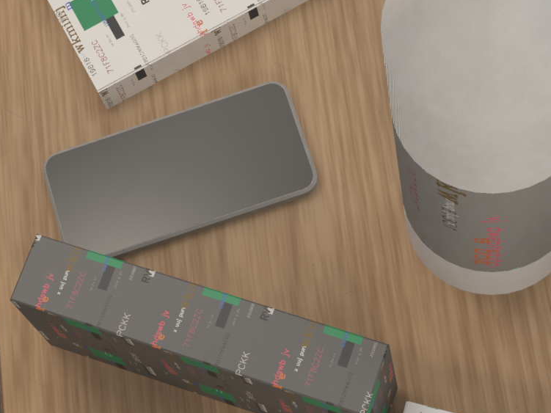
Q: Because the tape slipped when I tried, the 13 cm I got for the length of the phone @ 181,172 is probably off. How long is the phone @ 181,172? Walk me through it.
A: Depth ≈ 92.5 cm
Endpoints: (55, 216), (302, 133)
Size in pixels = √((302 - 55)² + (216 - 133)²) = 261 px
Focal length ≈ 1720 px
Real size = depth · size in pixels / focal length = 92.5 · 261 / 1720 = 14.0 cm
